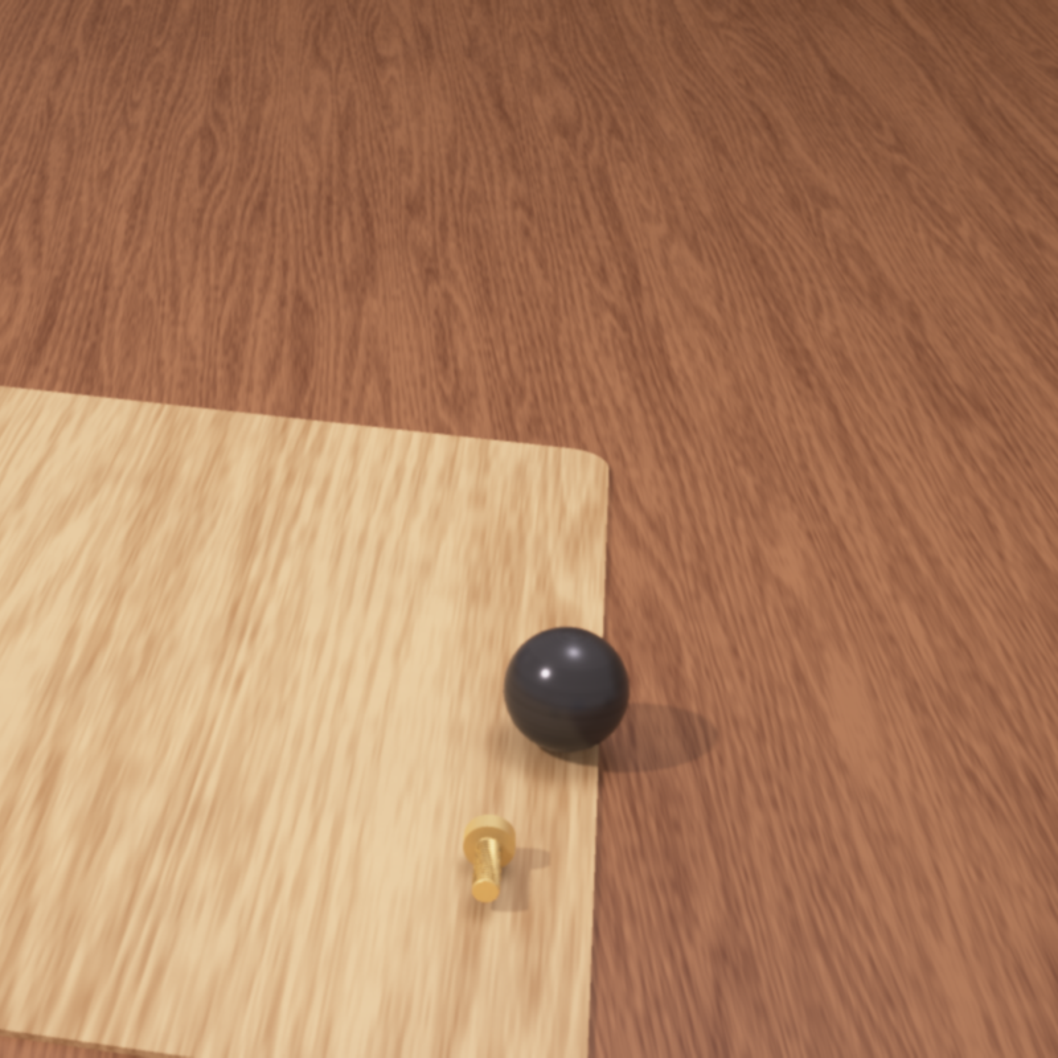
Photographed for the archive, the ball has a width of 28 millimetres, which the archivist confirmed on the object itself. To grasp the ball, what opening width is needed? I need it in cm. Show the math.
True size ≈ 2.8 cm (from the question)
No estimate is needed, so the answer is 2.8 cm.
